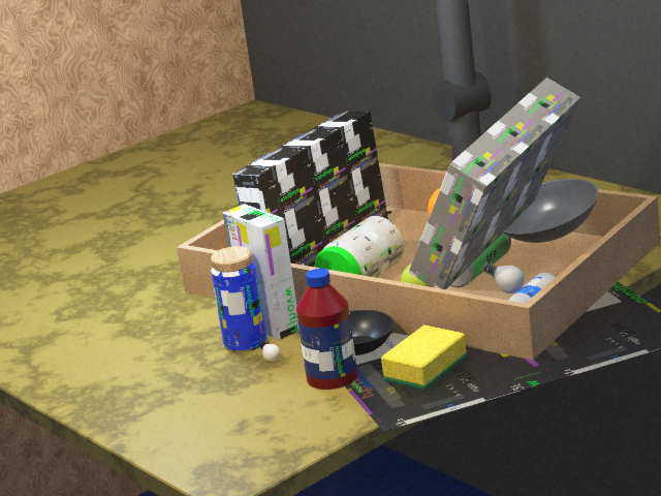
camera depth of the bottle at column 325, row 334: 192 centimetres
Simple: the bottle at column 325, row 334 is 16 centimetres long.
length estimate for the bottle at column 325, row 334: 16 centimetres
